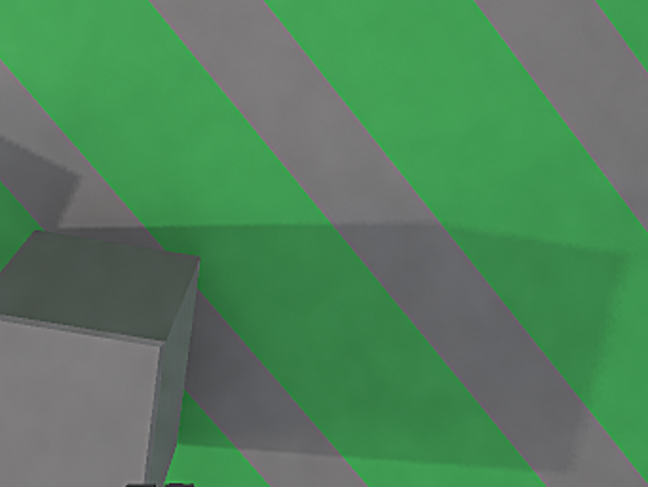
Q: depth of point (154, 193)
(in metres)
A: 0.29 m
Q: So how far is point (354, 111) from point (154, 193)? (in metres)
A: 0.05 m
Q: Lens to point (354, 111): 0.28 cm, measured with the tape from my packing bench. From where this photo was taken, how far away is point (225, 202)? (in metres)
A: 0.29 m
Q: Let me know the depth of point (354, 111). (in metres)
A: 0.28 cm can't be right. It looks like about 0.28 m.
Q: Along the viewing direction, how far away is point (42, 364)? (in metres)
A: 0.24 m
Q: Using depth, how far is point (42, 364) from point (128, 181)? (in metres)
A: 0.06 m
